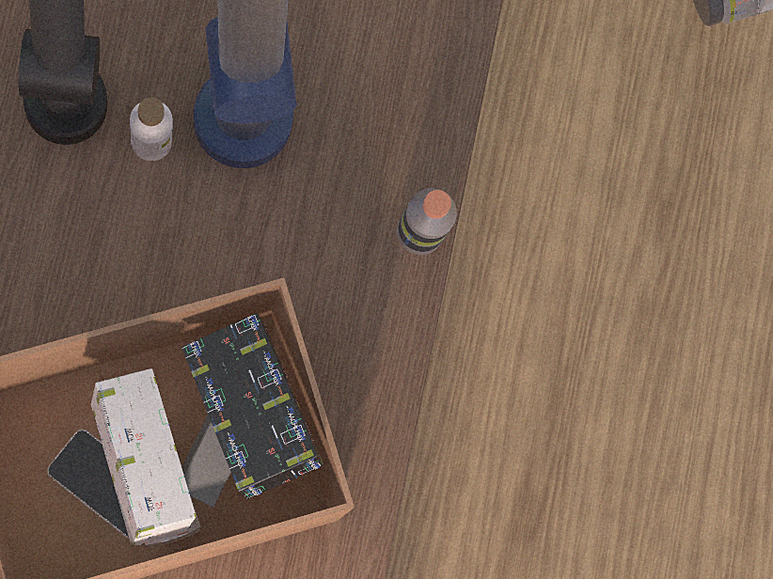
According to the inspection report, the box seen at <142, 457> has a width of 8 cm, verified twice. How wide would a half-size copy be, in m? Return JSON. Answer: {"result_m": 0.04}
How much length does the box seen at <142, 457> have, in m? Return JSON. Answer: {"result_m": 0.19}
